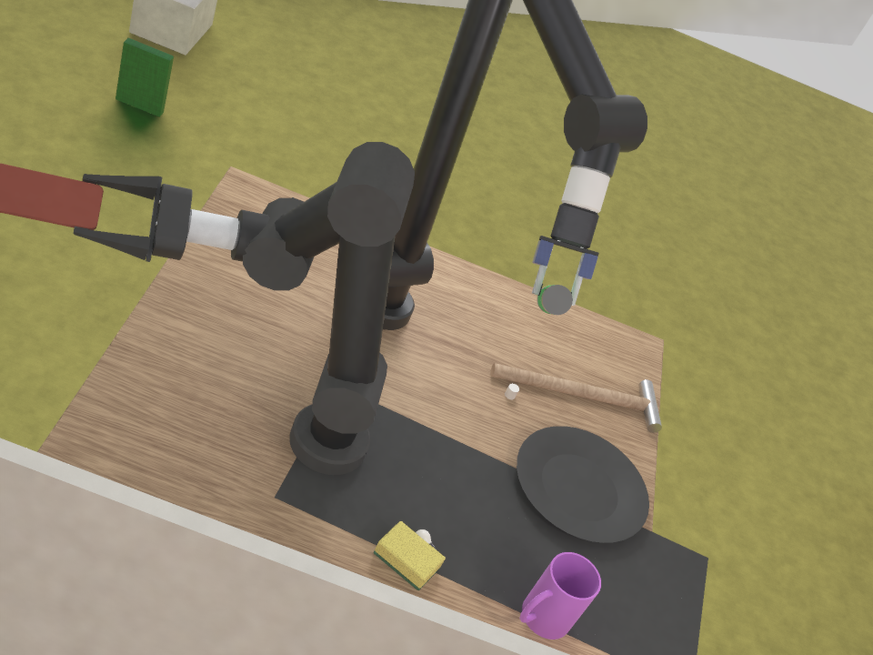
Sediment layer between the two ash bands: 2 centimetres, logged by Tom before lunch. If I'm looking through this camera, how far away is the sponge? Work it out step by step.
True size: about 9.2 cm
Endpoints: (385, 535), (433, 575)
Apparent size = sqrt((433 - 385)^2 + (575 - 535)^2) = 62 px
Focal length: about 1080 px
Distance = focal length * true size / apparent size = 1080 * 9.2 / 62 = 160.3 cm
